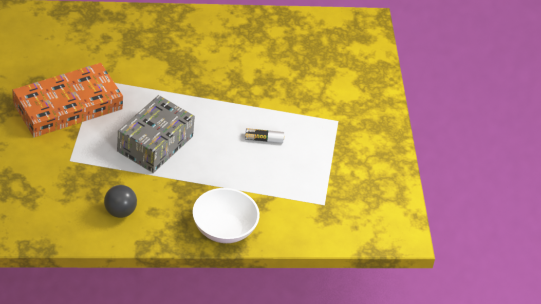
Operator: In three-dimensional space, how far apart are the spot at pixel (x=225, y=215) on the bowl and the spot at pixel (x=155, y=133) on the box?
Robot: 0.2 m
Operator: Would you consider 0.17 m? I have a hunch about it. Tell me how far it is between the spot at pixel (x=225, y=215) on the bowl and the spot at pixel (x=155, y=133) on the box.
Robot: 0.2 m
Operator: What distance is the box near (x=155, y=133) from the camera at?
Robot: 2.85 m
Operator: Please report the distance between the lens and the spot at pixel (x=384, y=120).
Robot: 3.01 m
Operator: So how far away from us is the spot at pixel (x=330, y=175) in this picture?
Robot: 2.9 m
